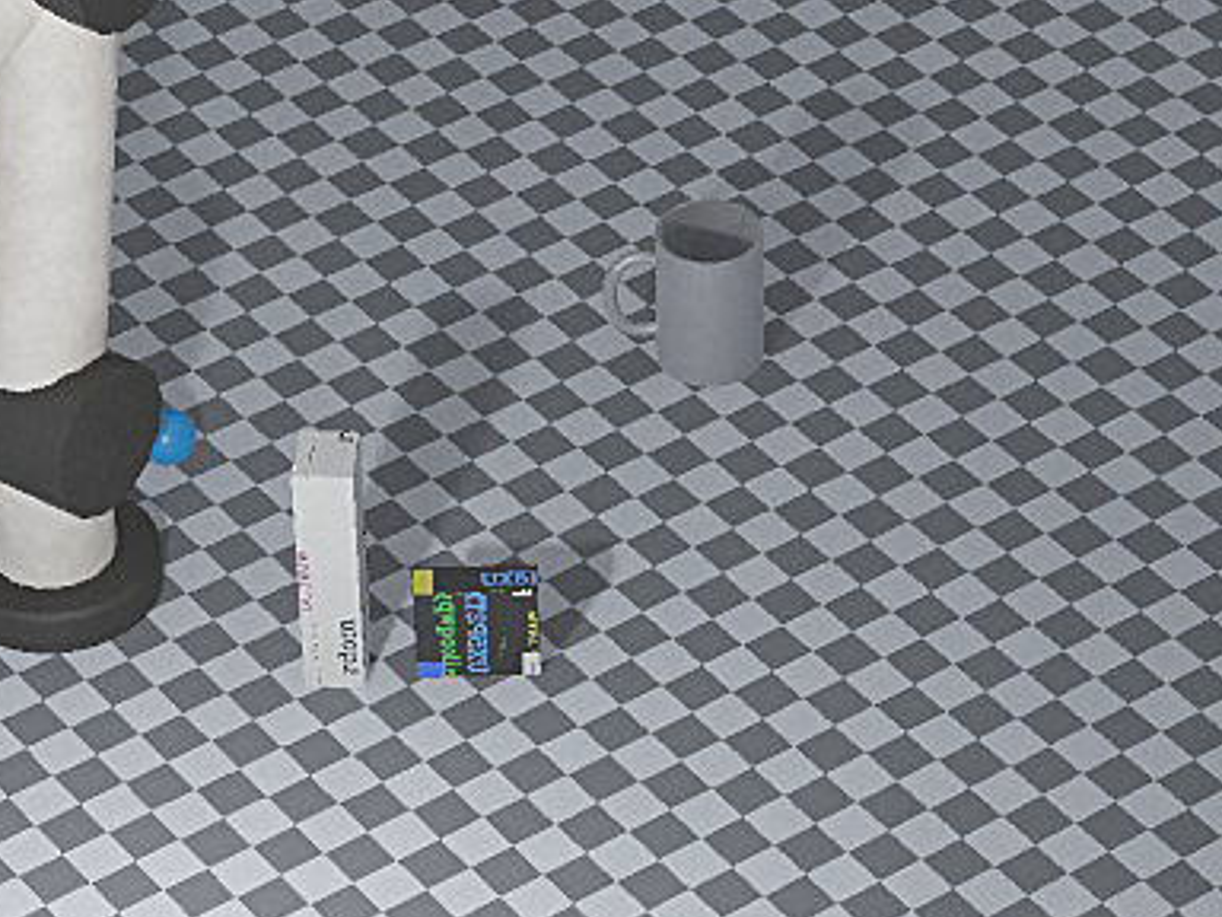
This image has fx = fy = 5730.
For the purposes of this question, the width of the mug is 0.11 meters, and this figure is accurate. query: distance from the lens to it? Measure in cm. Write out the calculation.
Real size = 11.0 cm, as given
Edges: (603, 292), (762, 292)
Size in the image = 762 - 603 = 159 px
Depth = focal length * real size / size in the image = 5730 * 11.0 / 159 = 396.4 cm
